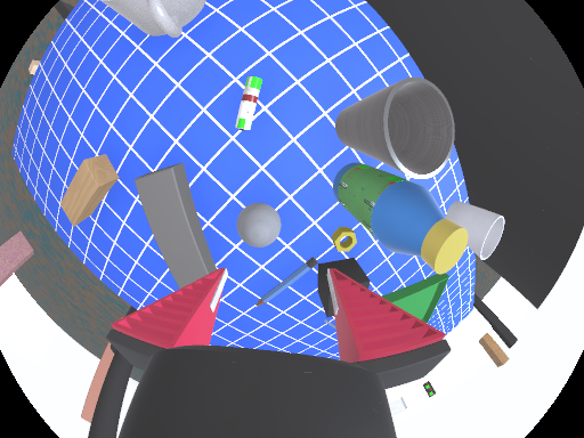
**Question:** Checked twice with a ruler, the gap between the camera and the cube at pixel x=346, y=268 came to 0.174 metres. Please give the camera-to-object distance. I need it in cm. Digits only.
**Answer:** 17.4

